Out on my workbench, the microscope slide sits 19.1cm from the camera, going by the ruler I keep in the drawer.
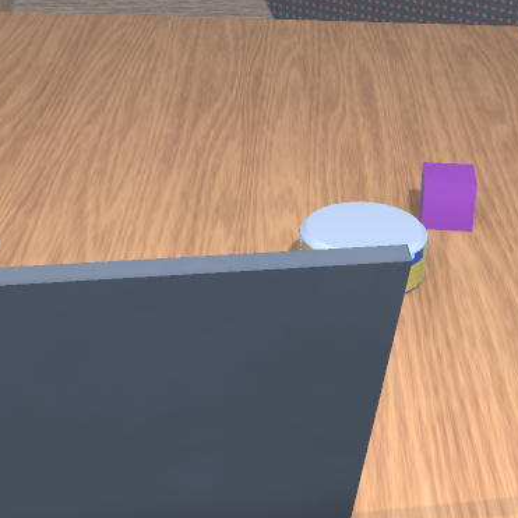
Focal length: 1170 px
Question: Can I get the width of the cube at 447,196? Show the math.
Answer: Depth ≈ 84.1 cm
Endpoints: (421, 195), (475, 198)
Apparent size = √((475 - 421)² + (198 - 195)²) = 54 px
Actual size = depth × apparent size / focal length = 84.1 × 54 / 1170 = 3.9 cm
